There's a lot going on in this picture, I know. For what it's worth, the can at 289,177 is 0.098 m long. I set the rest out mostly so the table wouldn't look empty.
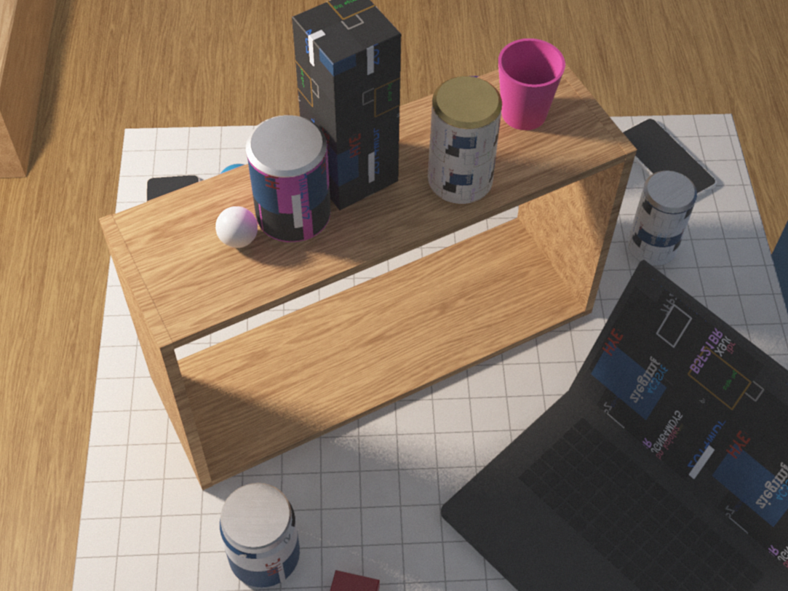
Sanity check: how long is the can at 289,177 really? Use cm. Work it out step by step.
Actual size = 9.8 cm (given)
There's nothing to calculate: the length is 9.8 cm.
